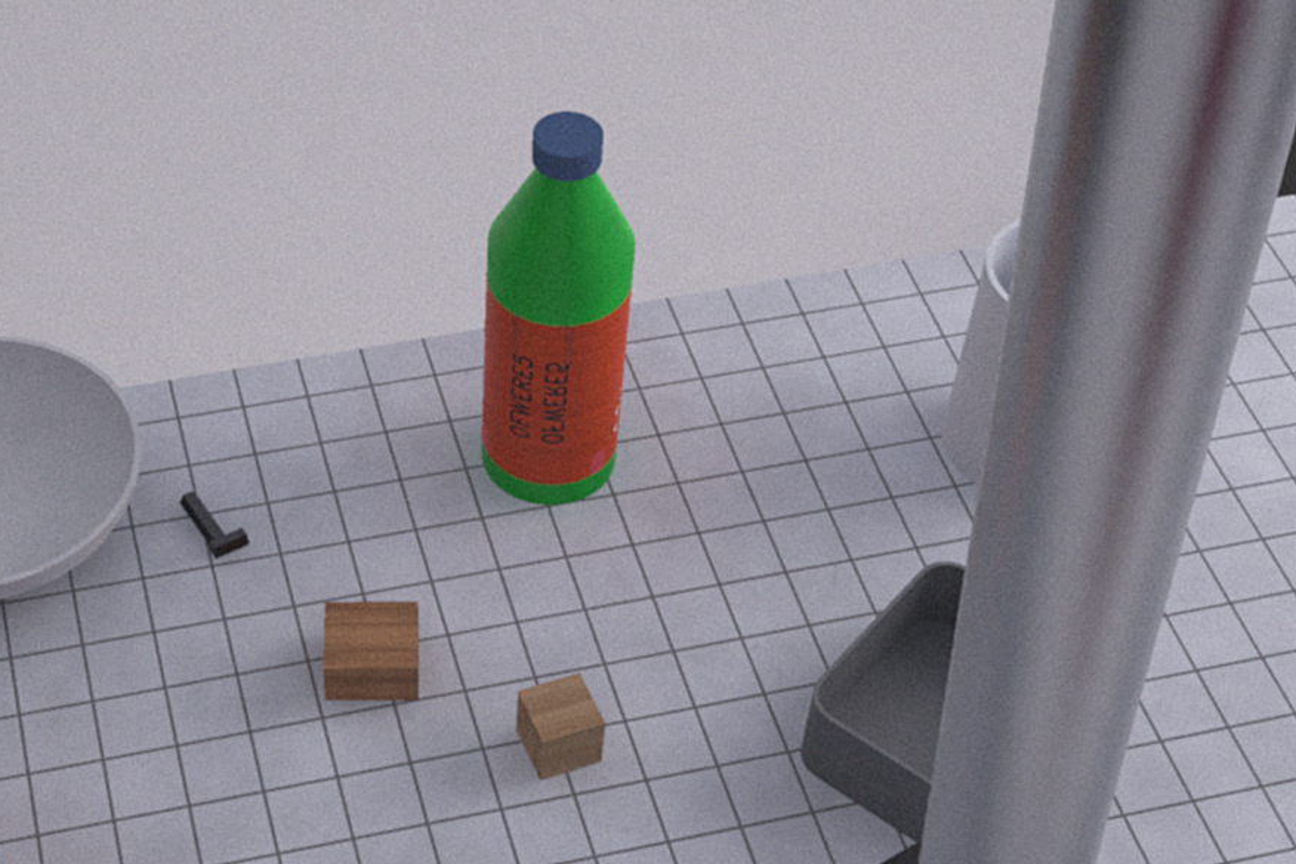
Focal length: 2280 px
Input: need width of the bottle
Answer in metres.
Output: 0.064 m
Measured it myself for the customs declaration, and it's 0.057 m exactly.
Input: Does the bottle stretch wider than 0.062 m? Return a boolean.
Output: false
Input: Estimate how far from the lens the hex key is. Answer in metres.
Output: 0.957 m
